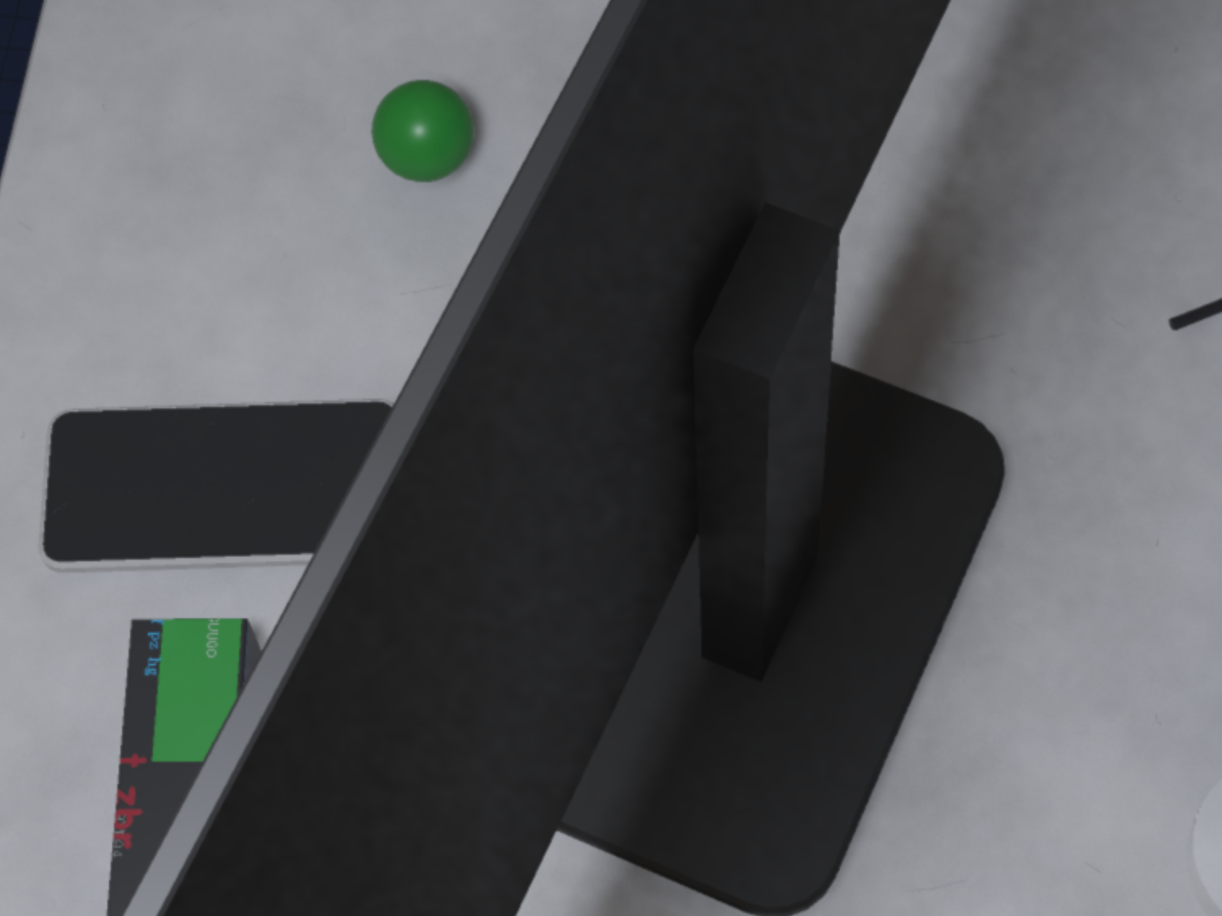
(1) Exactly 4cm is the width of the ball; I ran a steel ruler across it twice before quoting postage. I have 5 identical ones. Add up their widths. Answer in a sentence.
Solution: Going by the figure you gave, it's 20cm.
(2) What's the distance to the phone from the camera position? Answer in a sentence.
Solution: That's 110cm.
